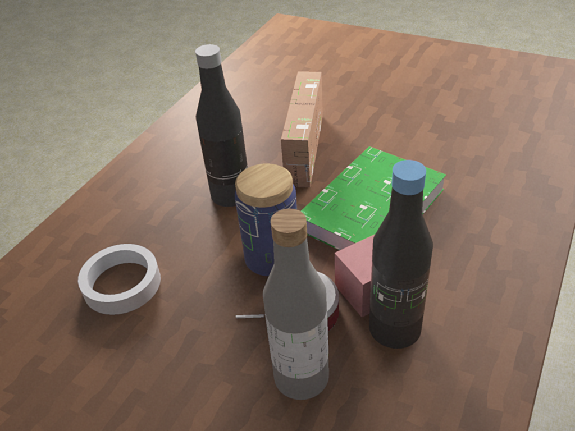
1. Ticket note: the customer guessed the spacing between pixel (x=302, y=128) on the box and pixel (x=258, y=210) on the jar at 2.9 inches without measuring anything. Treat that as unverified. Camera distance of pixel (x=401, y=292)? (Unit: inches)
24.5 inches
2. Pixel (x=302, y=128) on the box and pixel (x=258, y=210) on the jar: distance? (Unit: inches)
8.4 inches
